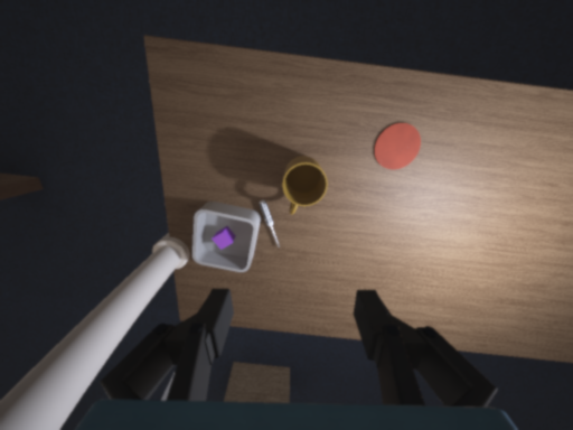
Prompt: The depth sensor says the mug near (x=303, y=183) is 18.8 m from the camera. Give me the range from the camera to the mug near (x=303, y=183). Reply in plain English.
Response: That 18.8 m doesn't fit this picture. I'd estimate 18.8in.

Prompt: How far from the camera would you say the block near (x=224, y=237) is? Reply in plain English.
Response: Its depth is about 19.8in.

